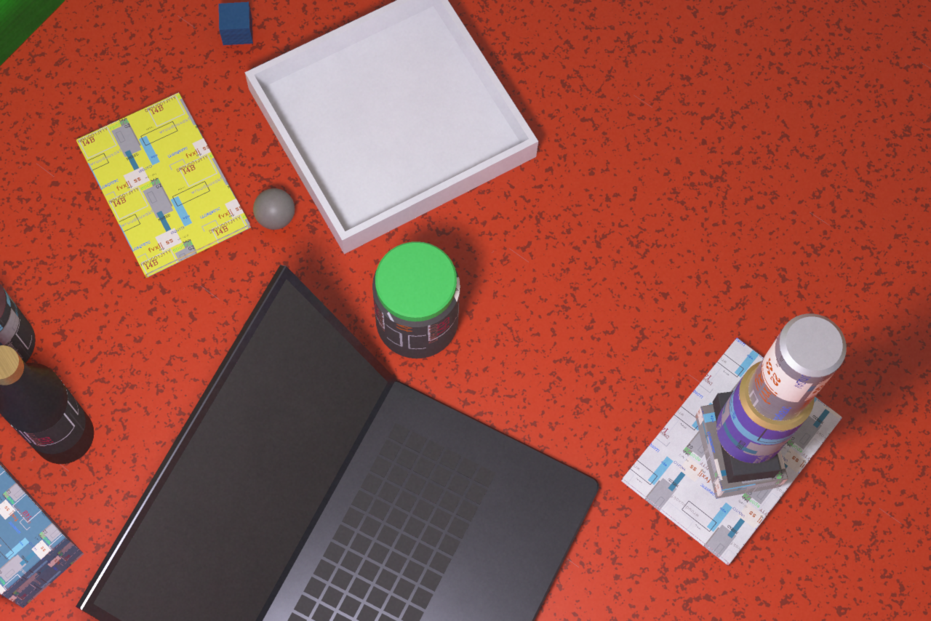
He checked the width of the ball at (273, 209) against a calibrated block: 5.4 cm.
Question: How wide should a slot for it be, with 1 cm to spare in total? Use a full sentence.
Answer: That would be 6.4 cm.

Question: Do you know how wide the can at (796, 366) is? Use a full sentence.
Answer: Measured across, the can at (796, 366) comes to 6.6 cm.

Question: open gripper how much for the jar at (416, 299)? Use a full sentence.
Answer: The span of the jar at (416, 299) from edge to edge is 10.6 cm.

